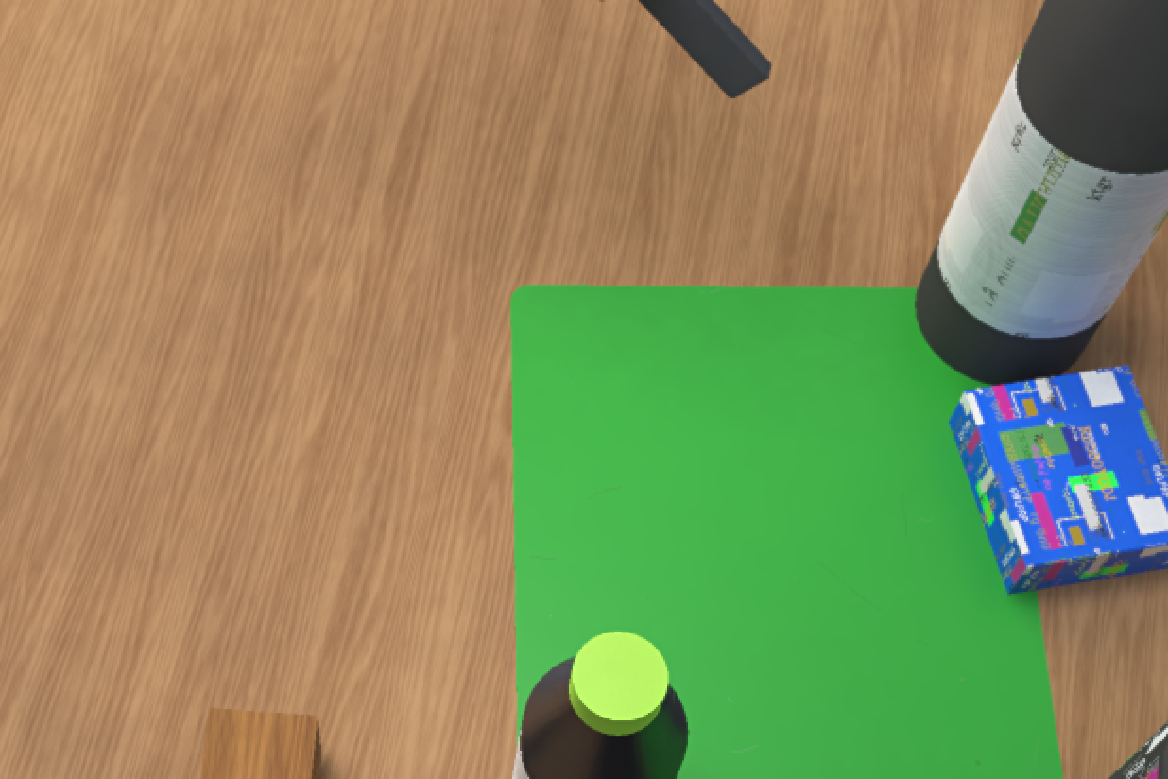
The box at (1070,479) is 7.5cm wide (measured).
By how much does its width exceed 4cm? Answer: 3.5cm.
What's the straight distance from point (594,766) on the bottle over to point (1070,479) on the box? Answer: 27.8cm.
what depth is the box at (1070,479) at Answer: 76.1cm.
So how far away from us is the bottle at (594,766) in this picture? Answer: 60.9cm.
